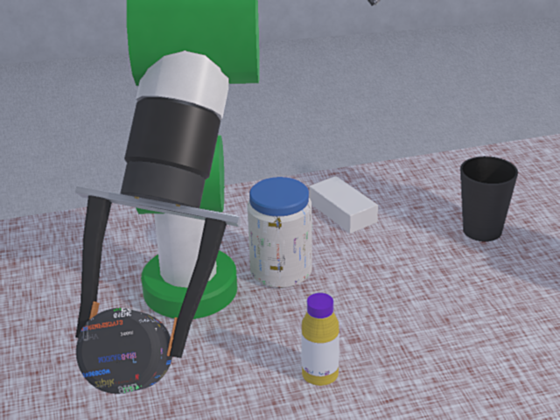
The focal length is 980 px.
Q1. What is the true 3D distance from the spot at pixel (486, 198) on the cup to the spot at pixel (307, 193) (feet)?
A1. 0.8 ft.

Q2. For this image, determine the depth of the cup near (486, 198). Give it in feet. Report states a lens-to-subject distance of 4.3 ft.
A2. 4.3 ft.

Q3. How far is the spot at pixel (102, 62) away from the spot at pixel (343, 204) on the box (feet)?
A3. 7.8 ft.

